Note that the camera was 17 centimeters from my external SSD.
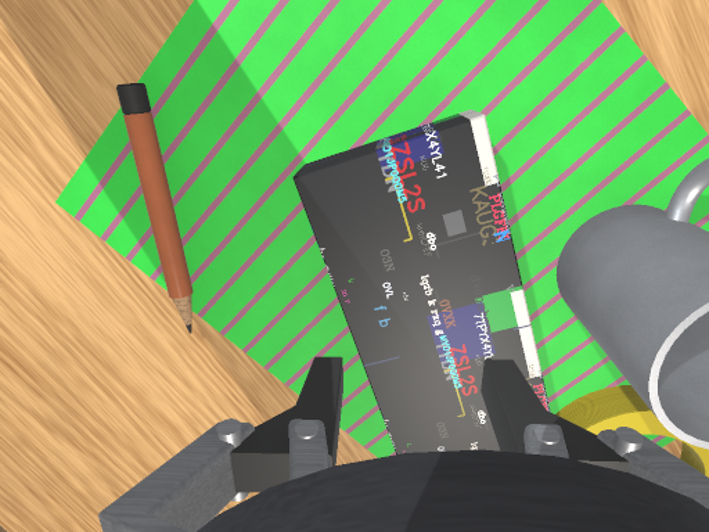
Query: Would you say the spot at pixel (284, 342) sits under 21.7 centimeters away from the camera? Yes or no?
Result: no
